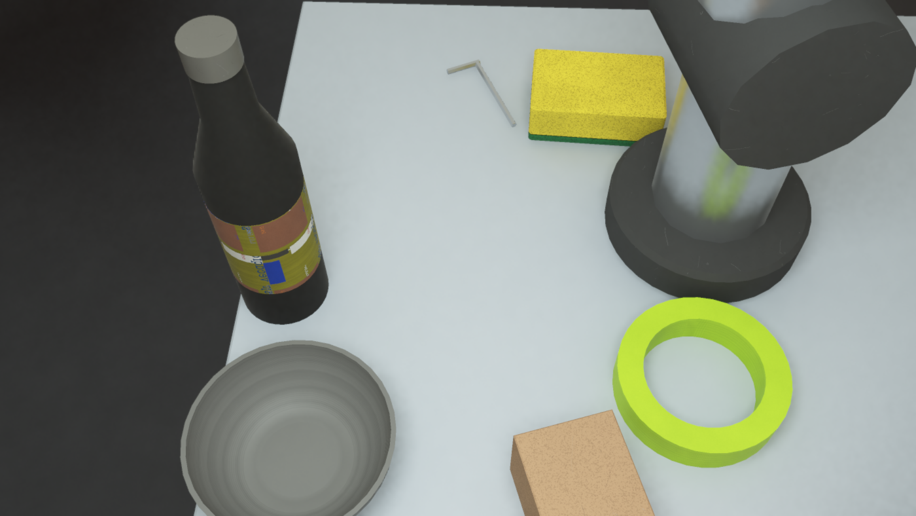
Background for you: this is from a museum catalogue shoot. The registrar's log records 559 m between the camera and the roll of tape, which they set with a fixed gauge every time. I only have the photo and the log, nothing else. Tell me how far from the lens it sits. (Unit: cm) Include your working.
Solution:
559 m can't be right, so I'll go by the picture.
Actual span ≈ 10.7 cm
Endpoints: (617, 354), (787, 411)
Span in pixels = √((787 - 617)² + (411 - 354)²) = 179 px
Focal length ≈ 900 px
Distance = focal length · actual span / span in pixels = 900 · 10.7 / 179 = 53.8 cm
